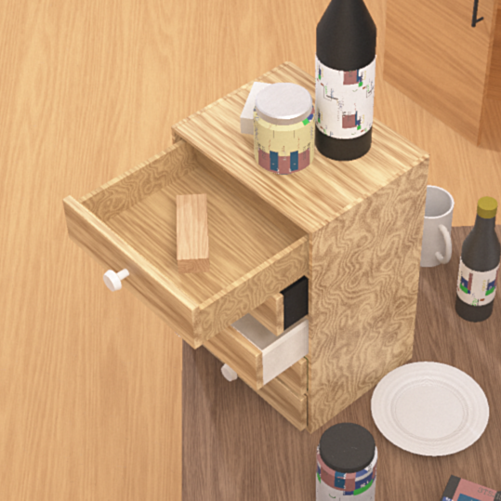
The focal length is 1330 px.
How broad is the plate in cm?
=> The width across the plate works out to 17 cm.
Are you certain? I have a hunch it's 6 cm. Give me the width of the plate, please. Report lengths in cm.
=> The plate has a width of 17 cm.
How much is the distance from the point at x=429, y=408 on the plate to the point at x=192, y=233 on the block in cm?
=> In the real scene, the point at x=429, y=408 on the plate and the point at x=192, y=233 on the block are separated by 49 cm, point to point.
